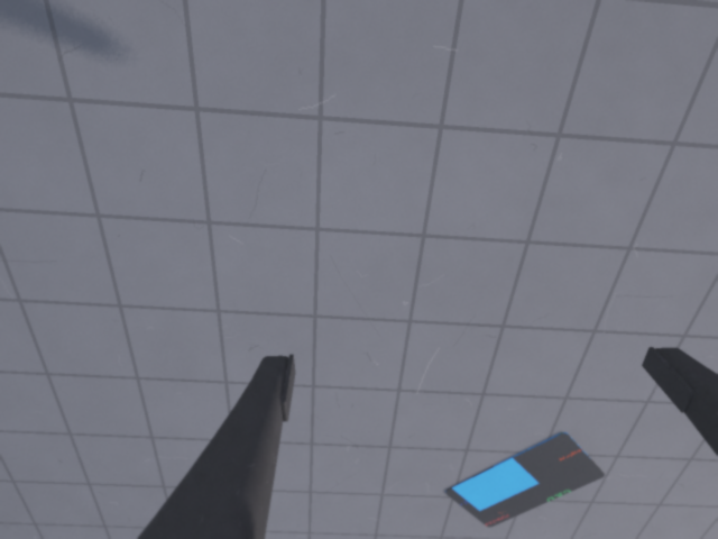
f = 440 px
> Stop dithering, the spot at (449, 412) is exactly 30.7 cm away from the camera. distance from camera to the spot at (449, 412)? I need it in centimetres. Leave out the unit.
30.7
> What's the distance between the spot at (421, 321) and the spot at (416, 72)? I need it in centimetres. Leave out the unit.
14
